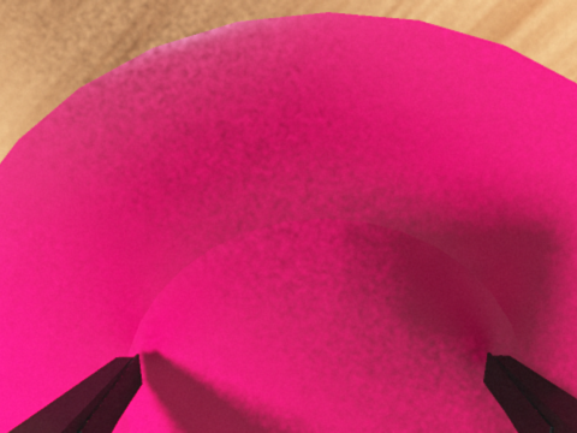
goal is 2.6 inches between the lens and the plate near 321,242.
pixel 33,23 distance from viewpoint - 3.4 inches
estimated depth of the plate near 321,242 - 3.5 inches
